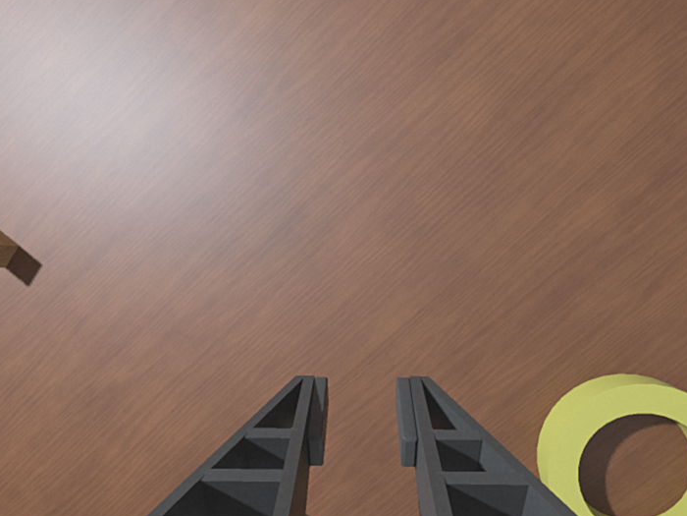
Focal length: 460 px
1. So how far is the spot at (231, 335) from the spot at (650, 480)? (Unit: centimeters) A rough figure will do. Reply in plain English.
Just about 29 centimetres.
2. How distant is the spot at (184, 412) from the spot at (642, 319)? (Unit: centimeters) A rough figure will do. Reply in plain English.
~32 centimetres
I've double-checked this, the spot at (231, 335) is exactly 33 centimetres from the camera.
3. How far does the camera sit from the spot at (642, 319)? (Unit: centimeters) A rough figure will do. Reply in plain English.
Depth: 29 centimetres.
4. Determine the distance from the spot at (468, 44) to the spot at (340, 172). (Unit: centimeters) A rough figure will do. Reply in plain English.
I get 12 centimetres.
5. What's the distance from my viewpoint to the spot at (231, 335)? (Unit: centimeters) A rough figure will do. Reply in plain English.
33 centimetres.
